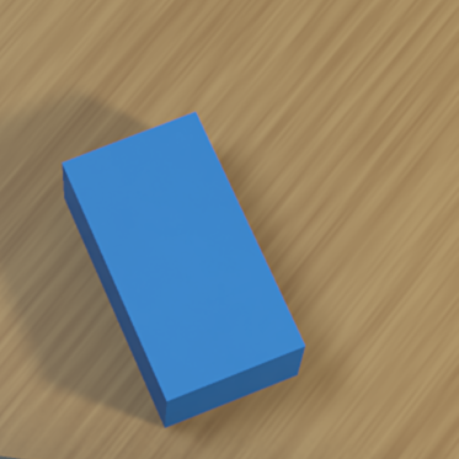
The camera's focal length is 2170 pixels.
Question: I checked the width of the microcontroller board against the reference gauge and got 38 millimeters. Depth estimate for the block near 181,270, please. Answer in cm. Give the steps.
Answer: True size ≈ 4.0 cm
Endpoints: (108, 300), (254, 236)
Apparent size = √((254 - 108)² + (300 - 236)²) = 159 px
Distance from the camera = focal length · true size / apparent size = 2170 · 4.0 / 159 = 54.6 cm
